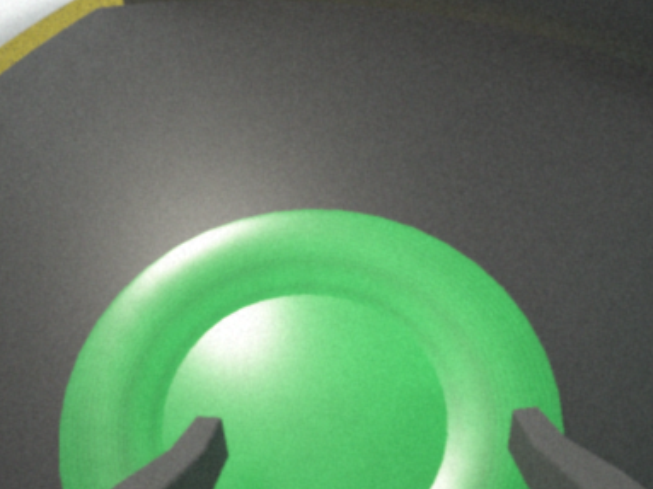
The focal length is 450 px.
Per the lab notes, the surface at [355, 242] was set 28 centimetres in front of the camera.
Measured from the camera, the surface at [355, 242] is 28 centimetres away.
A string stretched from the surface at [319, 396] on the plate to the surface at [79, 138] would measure 38 centimetres.
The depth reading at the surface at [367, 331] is 25 centimetres.
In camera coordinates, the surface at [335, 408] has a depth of 22 centimetres.
